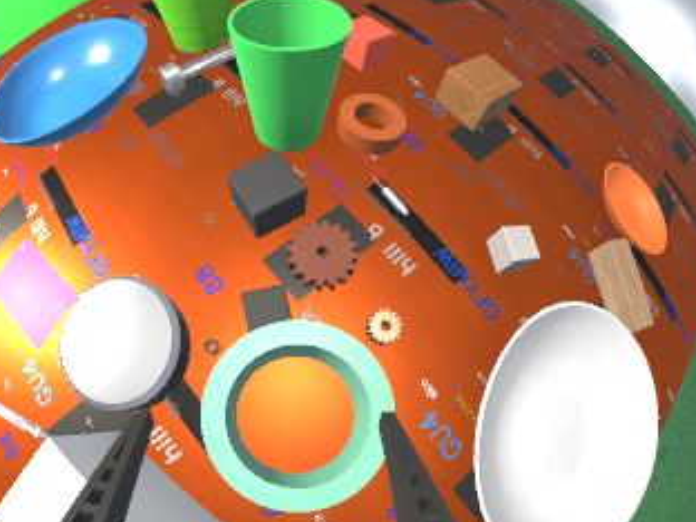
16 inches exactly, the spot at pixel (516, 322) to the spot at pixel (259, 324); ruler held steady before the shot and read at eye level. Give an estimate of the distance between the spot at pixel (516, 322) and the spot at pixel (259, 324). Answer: 16 inches
